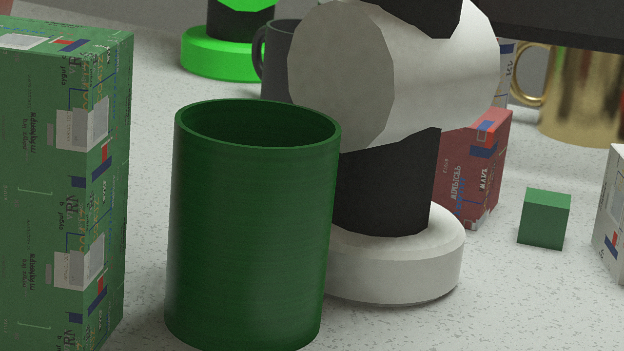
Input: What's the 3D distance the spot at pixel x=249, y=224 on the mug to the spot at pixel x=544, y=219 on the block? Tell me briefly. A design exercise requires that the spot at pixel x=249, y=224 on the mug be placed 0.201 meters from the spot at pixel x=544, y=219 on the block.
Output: Approximately 0.267 meters.
